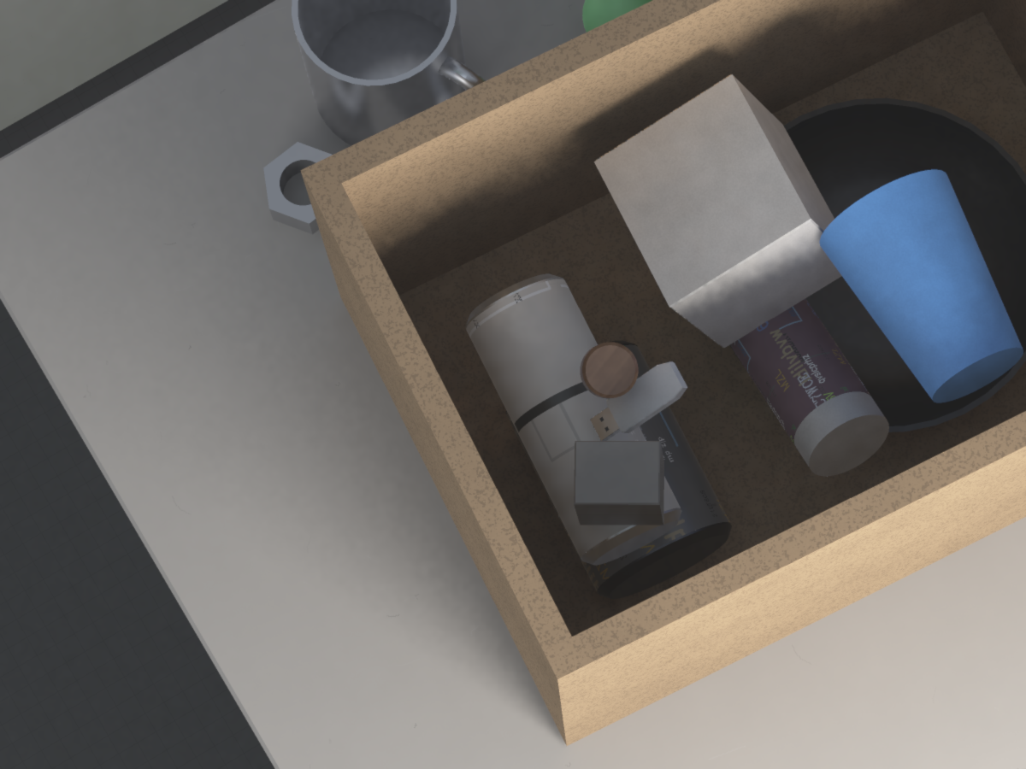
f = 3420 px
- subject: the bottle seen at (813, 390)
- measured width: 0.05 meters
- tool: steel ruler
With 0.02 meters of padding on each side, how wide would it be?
Going by the figure you gave, it's 0.09 meters.
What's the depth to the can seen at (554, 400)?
The camera sees the can seen at (554, 400) at a depth of 1.9 meters.
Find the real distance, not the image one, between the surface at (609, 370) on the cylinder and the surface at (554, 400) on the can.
Between the surface at (609, 370) on the cylinder and the surface at (554, 400) on the can, the distance is 0.06 meters.
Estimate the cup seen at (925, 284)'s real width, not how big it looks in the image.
Width-wise, the cup seen at (925, 284) comes in at 0.07 meters.
